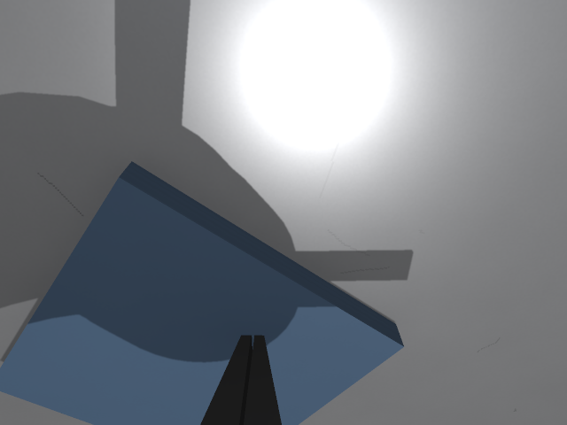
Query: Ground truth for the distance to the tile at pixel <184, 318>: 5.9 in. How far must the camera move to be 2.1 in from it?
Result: 3.8 in.
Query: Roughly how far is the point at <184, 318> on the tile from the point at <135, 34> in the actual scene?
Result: 4 in.
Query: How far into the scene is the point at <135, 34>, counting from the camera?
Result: 4.3 in.
